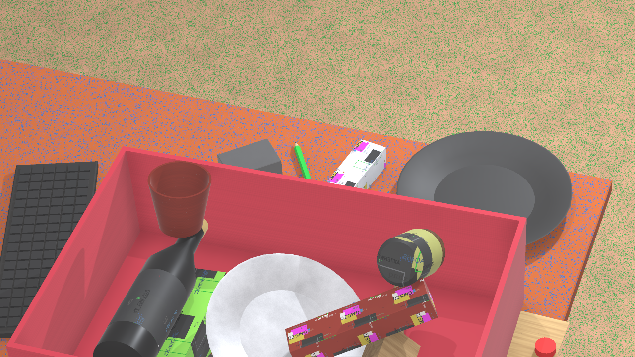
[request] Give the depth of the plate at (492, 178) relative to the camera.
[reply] It's 2.7 metres away.
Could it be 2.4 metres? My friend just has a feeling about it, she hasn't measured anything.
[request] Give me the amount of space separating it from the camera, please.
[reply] Its depth is about 2.7 metres.
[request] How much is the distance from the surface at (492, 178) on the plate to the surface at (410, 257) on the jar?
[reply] About 0.4 metres apart.
